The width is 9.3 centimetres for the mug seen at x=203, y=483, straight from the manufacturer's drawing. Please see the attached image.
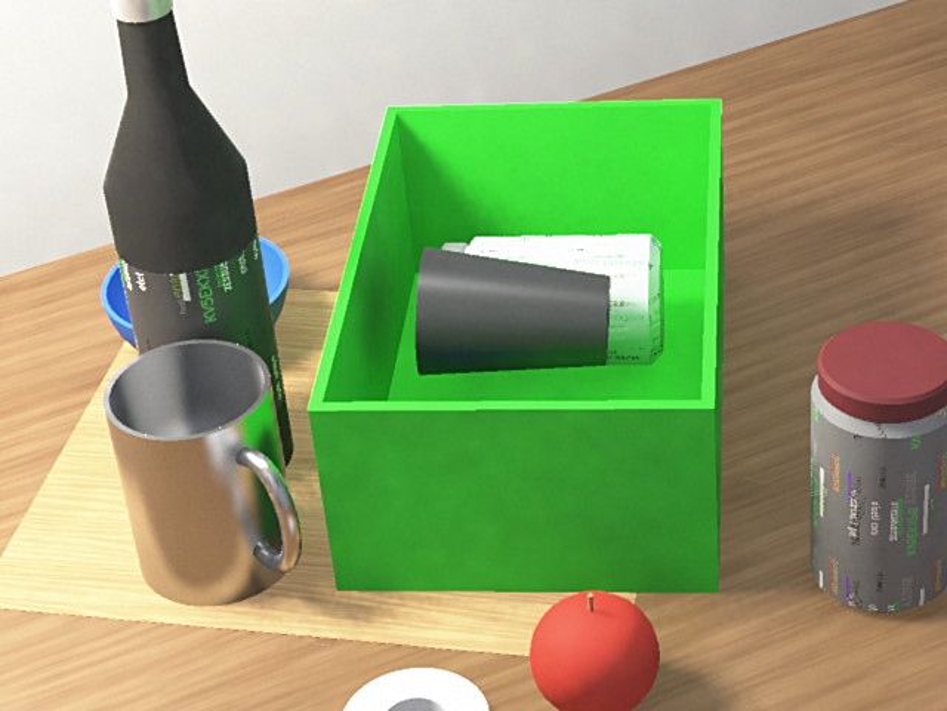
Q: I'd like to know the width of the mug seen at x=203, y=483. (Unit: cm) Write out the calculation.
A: True span = 9.3 cm (as stated)
Answer: 9.3 cm
